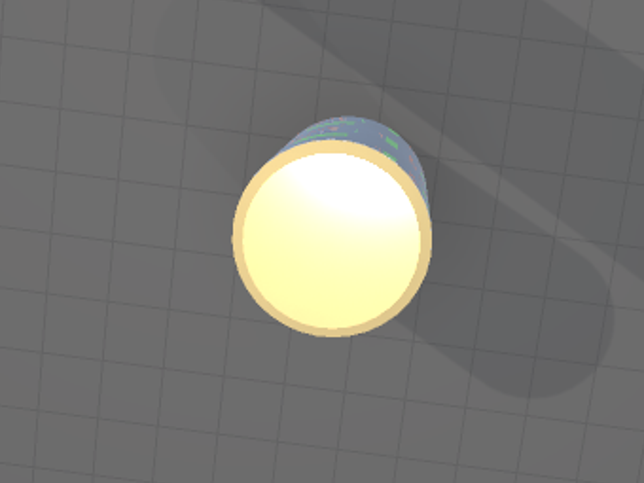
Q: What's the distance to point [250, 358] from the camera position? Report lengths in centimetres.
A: 52.4
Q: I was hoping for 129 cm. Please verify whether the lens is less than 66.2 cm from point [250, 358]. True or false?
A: True
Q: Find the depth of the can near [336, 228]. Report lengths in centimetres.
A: 38.8
